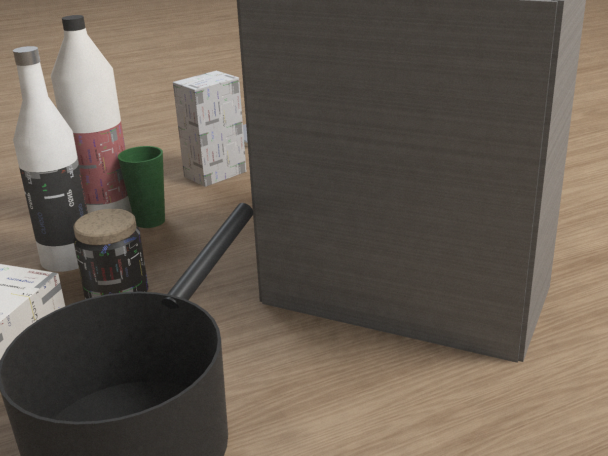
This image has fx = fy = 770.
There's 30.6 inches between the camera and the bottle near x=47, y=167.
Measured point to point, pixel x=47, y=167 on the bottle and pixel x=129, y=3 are 60.3 inches apart.
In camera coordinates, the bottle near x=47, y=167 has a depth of 30.6 inches.
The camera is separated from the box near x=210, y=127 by 39 inches.
